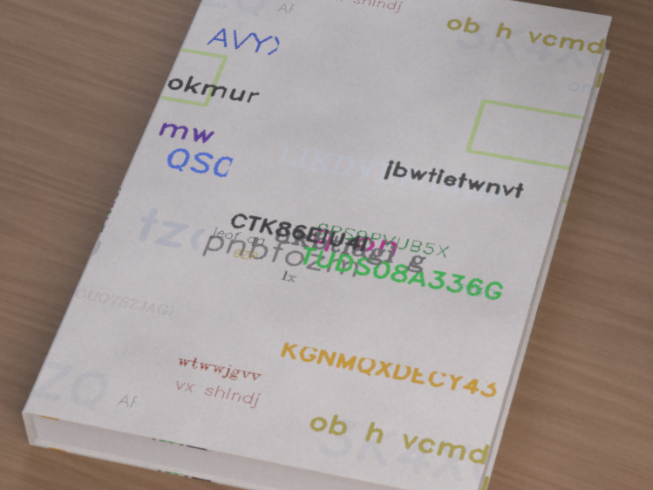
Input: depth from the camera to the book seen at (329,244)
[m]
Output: around 0.833 metres
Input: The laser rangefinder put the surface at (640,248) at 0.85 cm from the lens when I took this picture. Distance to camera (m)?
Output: About 0.85 metres, going by the photo. Is 0.85 cm a typo?
